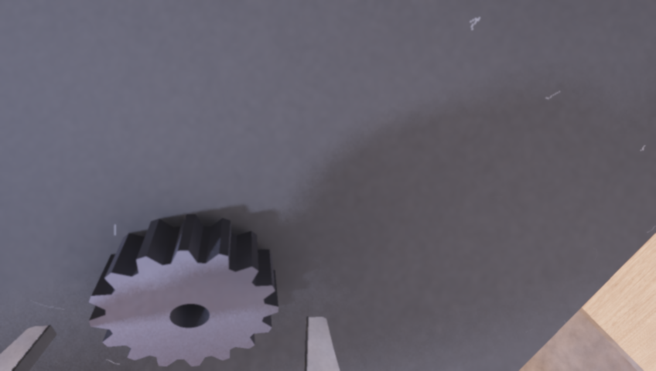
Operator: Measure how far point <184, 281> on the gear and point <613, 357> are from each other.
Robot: It comes to 162cm.
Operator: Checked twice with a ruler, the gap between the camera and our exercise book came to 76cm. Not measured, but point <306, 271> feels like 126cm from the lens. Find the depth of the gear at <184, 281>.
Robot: Roughly 11cm from the viewpoint.
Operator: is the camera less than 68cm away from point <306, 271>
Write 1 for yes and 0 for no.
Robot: 1
